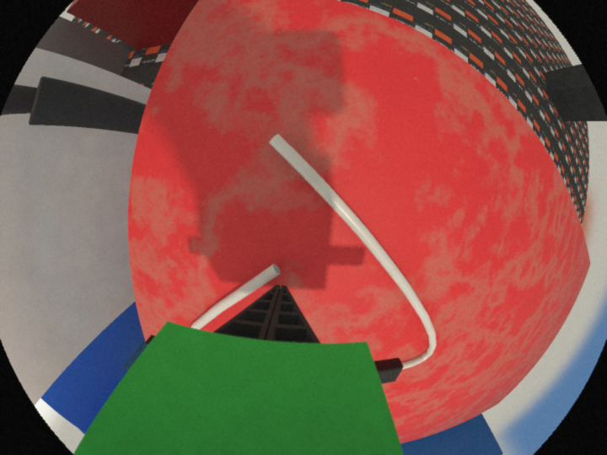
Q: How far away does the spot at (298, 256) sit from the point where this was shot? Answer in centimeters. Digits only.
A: 11.3
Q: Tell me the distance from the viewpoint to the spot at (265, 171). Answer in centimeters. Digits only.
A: 10.1
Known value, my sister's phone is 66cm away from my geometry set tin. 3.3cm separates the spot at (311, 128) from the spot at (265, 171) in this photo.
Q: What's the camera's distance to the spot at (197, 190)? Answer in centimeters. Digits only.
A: 10.4
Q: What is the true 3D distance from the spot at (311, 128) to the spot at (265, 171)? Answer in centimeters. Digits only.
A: 3.3
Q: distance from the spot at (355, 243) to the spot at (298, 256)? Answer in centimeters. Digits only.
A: 3.3
